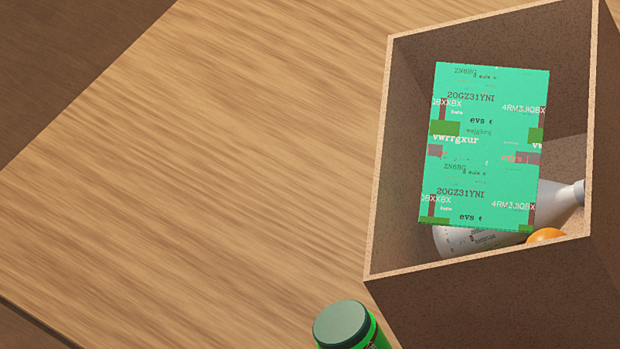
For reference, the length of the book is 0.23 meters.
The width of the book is 0.16 meters.
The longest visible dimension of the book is 0.23 meters.
